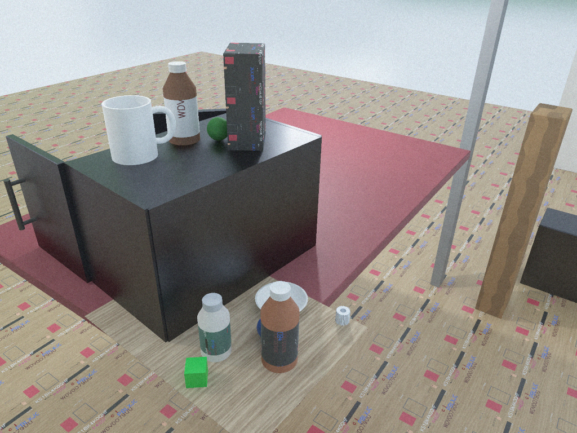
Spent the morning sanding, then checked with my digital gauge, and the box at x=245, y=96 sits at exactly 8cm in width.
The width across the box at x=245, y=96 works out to 8cm.
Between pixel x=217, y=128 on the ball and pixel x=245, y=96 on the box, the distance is 11.3cm.
